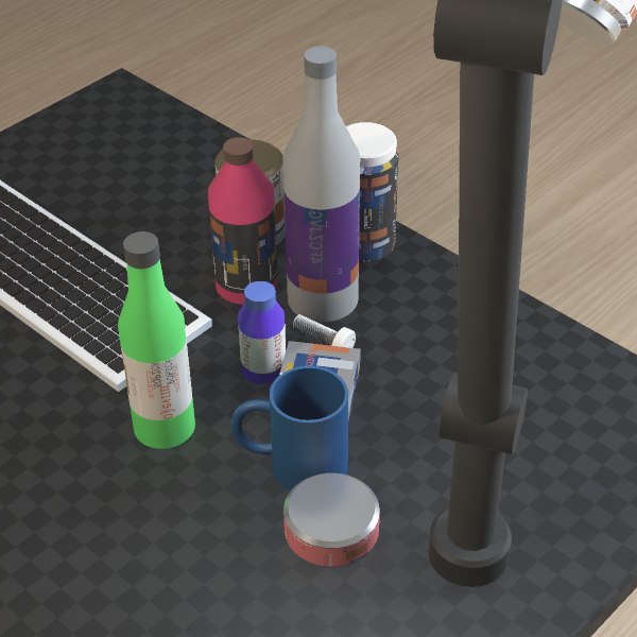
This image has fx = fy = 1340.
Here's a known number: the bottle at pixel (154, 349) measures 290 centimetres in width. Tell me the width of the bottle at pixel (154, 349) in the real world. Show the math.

290 centimetres can't be right, so I'll go by the picture.
Depth: about 120.5 cm
Opposite edges: (121, 344), (184, 335)
Size in the image = sqrt((184 - 121)^2 + (344 - 335)^2) = 64 px
True size = depth * size in the image / focal length = 120.5 * 64 / 1340 = 5.8 cm
